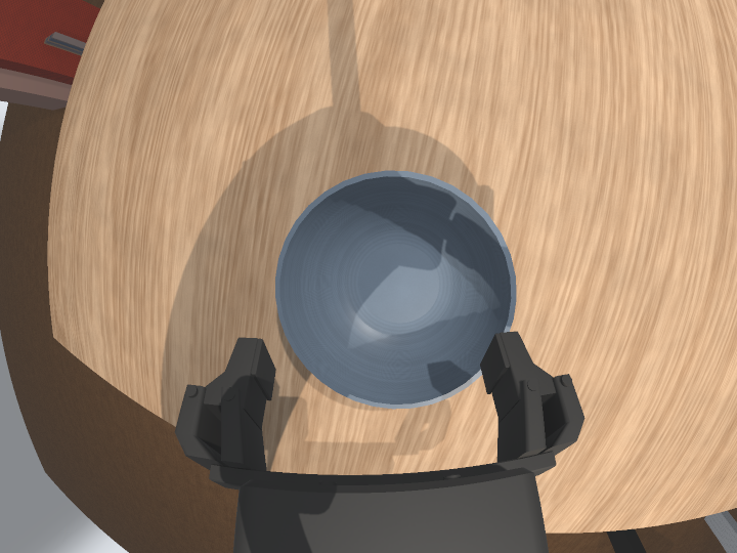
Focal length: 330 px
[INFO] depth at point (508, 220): 190 millimeters
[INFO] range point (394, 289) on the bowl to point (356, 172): 79 millimeters
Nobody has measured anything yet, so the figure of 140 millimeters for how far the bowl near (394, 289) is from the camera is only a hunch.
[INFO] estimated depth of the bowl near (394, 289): 207 millimeters
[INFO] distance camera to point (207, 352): 250 millimeters
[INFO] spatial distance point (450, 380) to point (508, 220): 104 millimeters
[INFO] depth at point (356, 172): 204 millimeters
